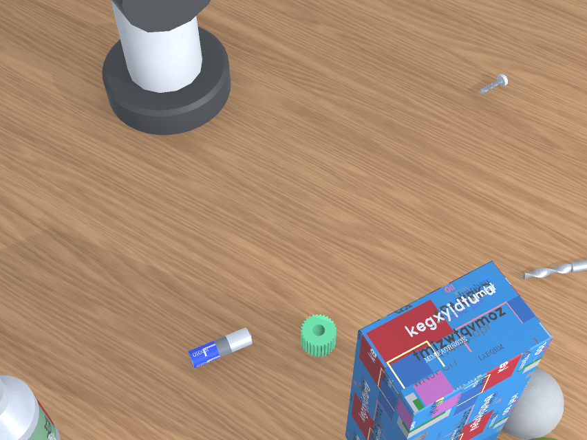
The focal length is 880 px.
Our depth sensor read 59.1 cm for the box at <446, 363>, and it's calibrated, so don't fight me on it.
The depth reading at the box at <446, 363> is 59.1 cm.
